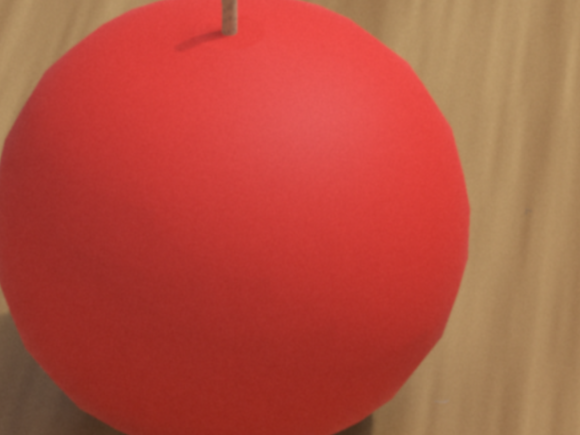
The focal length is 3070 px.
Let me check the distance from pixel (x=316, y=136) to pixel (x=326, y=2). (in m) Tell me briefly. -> They're about 0.17 m apart.
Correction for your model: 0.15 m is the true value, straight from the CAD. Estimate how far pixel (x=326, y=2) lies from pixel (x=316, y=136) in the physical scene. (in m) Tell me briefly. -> You said it's 0.15 m.
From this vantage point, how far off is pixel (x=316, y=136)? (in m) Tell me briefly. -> 0.41 m.
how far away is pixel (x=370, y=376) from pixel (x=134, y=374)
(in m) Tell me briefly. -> I get 0.03 m.
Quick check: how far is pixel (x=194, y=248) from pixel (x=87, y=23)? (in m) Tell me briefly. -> I get 0.15 m.
